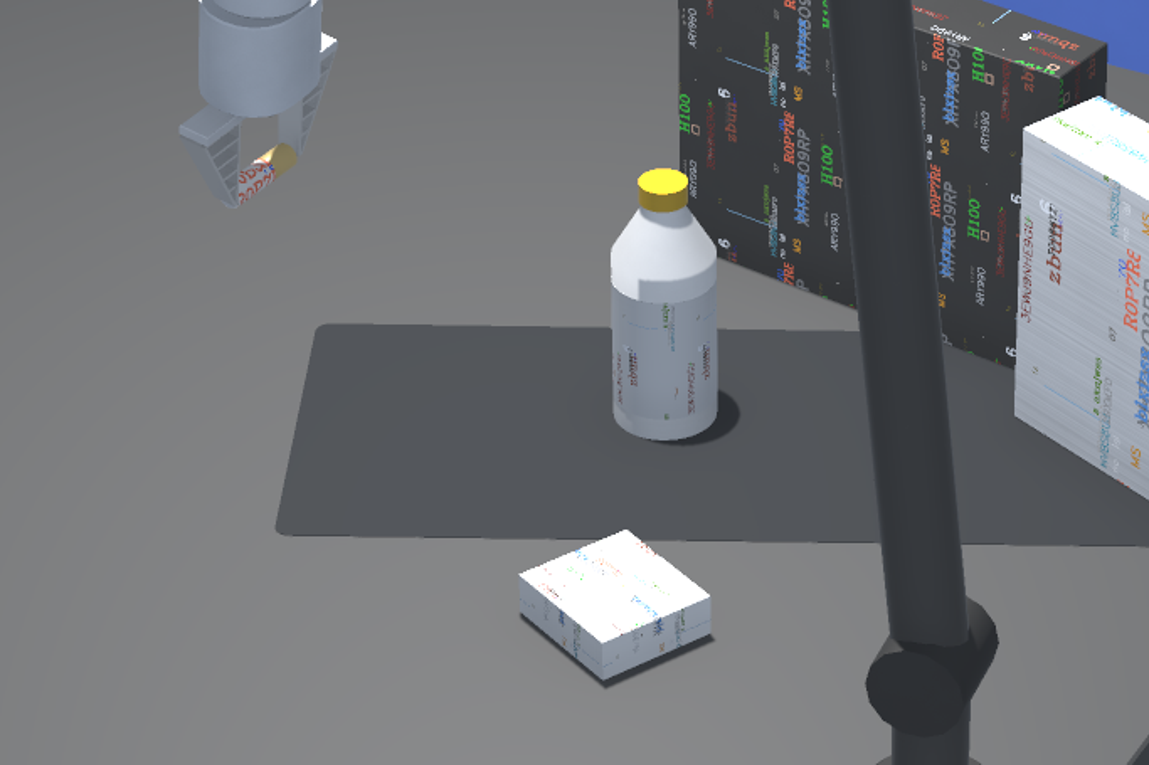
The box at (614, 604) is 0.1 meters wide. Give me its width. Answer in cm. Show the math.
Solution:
Real size = 10.0 cm (your figure)
So the width is 10.0 cm.
